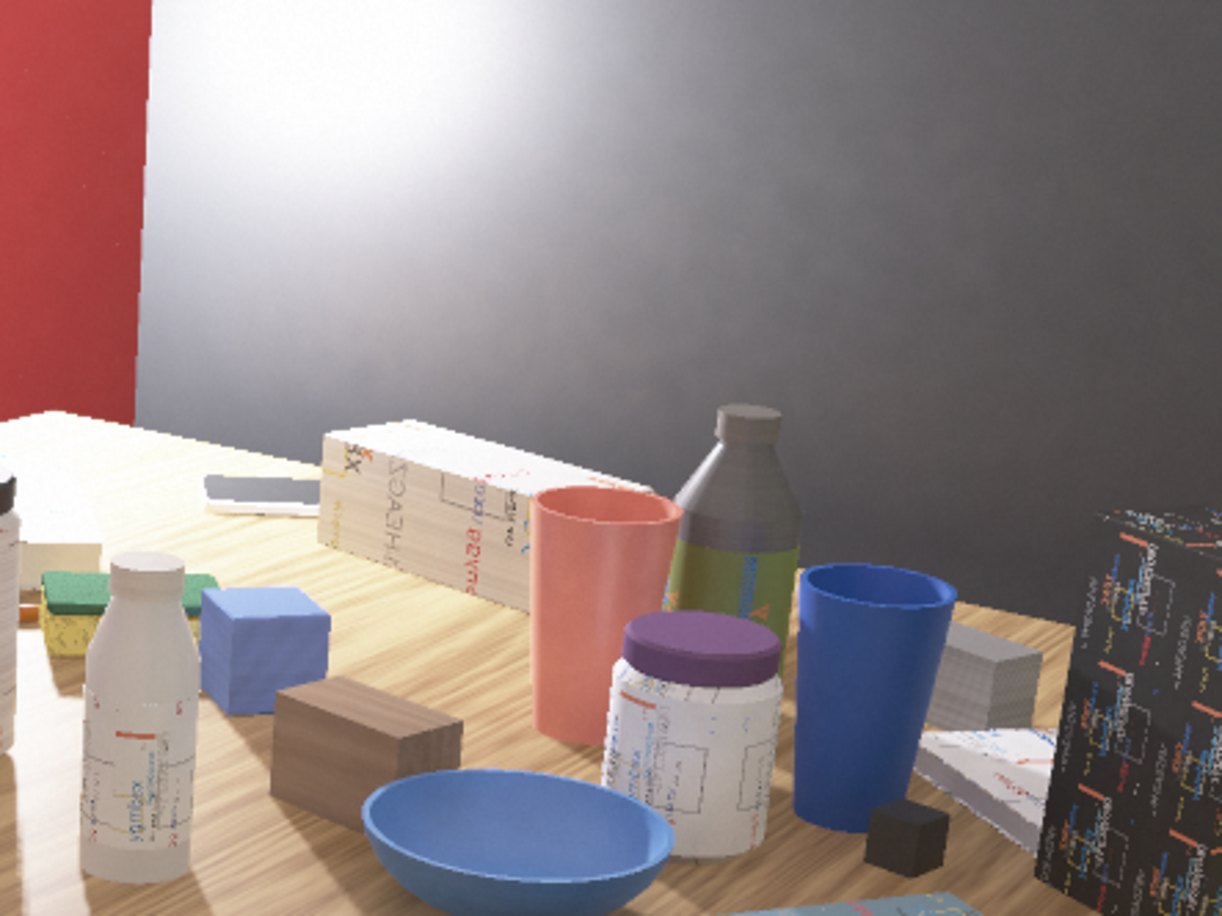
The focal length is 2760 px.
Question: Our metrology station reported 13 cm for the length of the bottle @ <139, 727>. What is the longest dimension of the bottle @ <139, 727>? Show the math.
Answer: Real size ≈ 13.0 cm, as given
There's nothing to calculate: the length is 13.0 cm.
